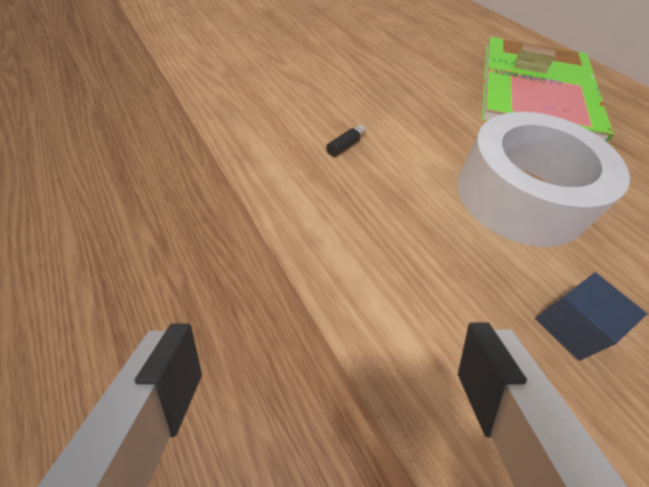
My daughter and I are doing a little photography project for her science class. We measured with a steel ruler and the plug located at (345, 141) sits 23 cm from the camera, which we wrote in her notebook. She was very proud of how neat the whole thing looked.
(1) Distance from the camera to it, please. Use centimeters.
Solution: 23 cm
